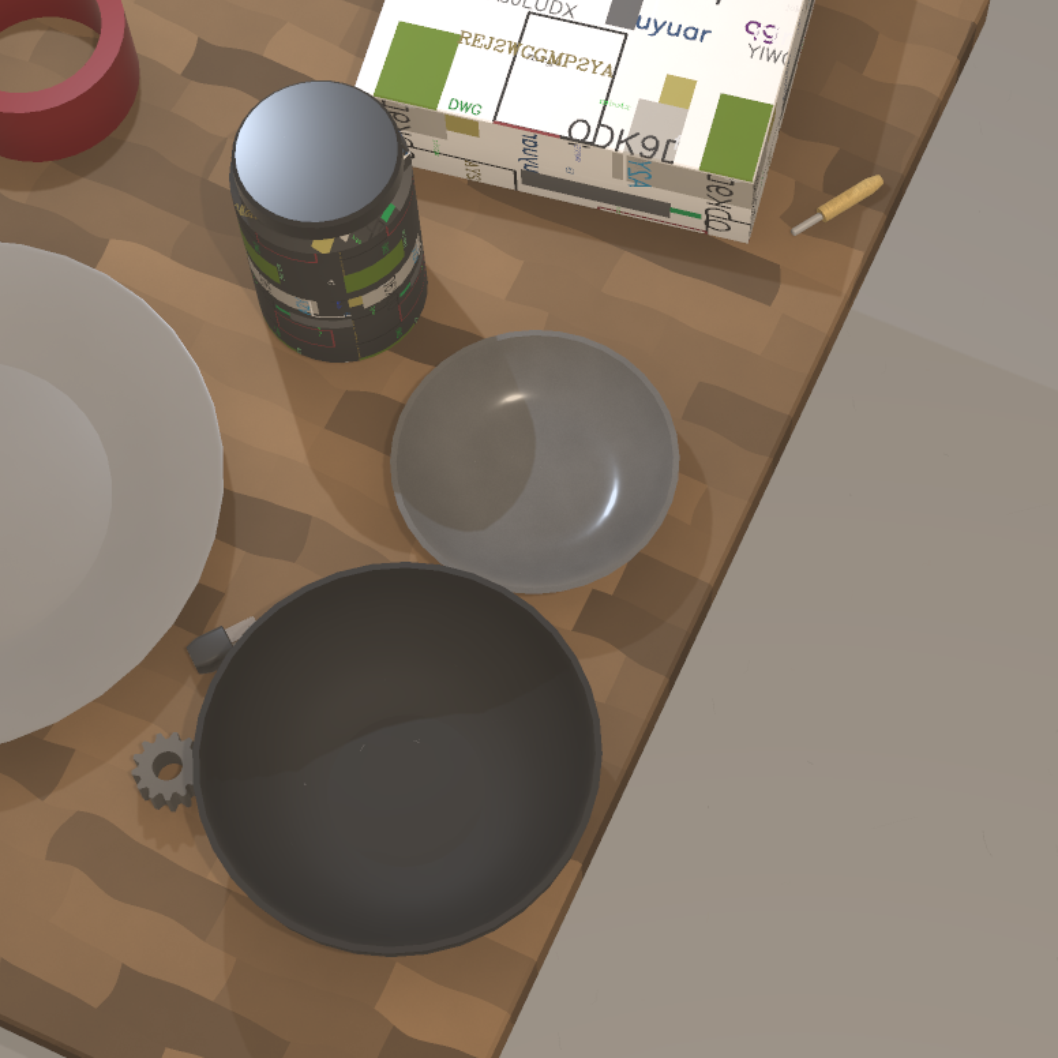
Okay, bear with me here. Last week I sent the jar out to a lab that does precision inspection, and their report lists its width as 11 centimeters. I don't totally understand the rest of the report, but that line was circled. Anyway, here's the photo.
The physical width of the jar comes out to 11 centimeters.
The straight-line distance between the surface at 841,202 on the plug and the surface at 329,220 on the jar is 39 centimeters.
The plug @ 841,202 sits 190 centimeters from the camera.
